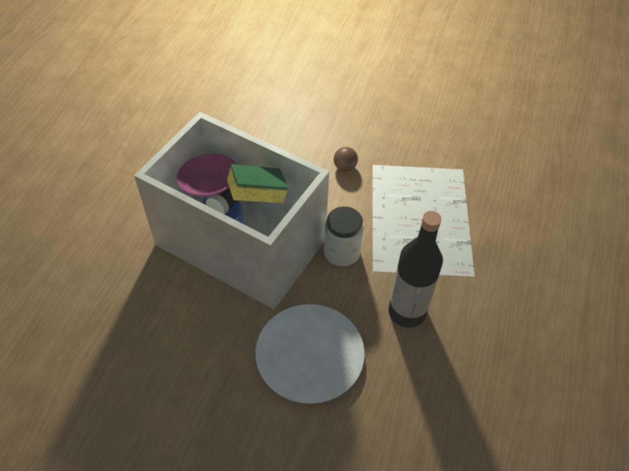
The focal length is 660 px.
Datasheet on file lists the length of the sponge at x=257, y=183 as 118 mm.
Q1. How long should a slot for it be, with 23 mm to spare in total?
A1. Going by the figure you gave, it's 141 mm.

